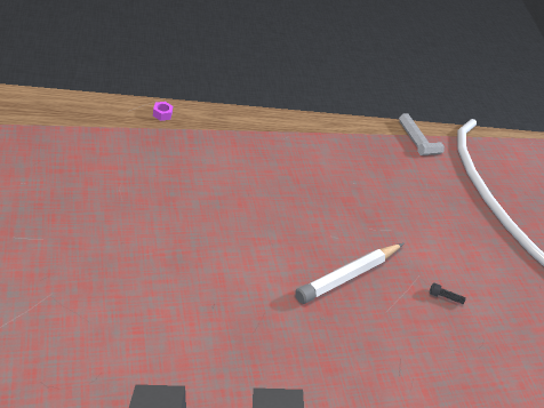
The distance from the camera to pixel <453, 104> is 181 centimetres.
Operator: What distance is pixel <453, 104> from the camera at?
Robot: 181 centimetres.
